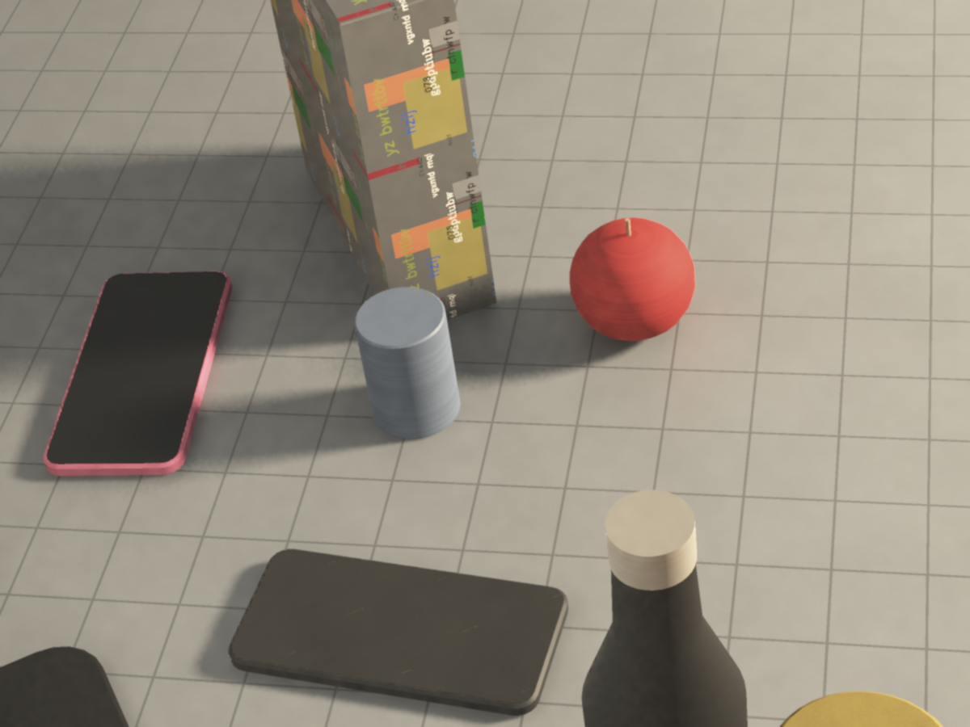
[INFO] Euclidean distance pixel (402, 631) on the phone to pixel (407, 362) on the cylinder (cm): 14.2
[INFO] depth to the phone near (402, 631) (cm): 94.6
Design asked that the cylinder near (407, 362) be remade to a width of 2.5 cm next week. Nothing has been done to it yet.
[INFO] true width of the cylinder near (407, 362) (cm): 4.5
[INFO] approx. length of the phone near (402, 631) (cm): 15.1
